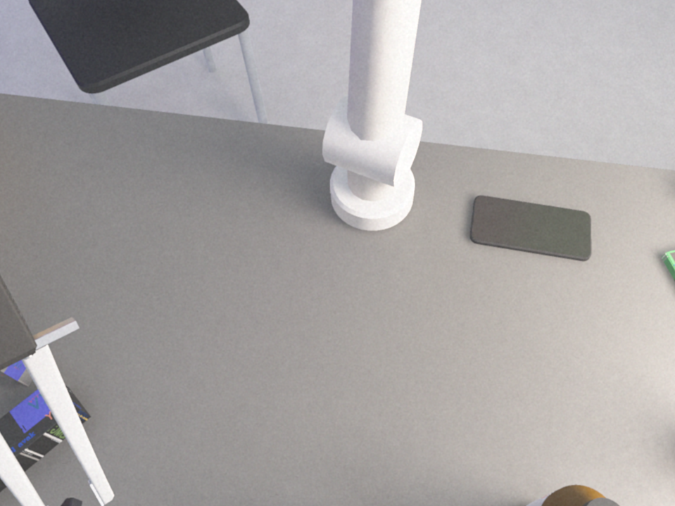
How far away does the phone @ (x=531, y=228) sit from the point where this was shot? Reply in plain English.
Its depth is about 0.684 m.
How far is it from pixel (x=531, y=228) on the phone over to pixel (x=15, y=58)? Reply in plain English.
About 2.021 m.
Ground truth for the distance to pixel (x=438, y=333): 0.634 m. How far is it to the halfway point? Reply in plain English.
Going by the figure you gave, it's 0.317 m.
